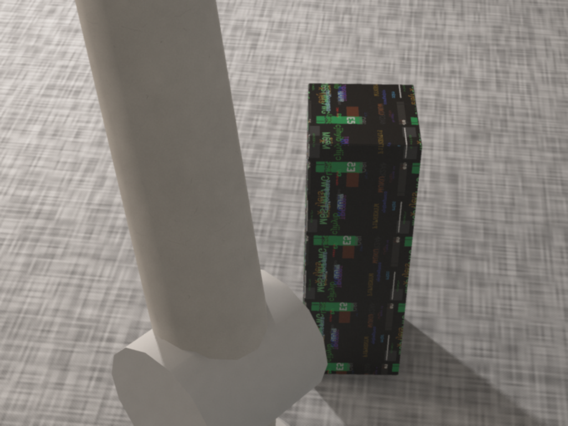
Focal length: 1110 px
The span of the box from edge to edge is 7.3 cm.
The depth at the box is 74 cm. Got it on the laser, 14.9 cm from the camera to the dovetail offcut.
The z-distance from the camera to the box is 74 cm.
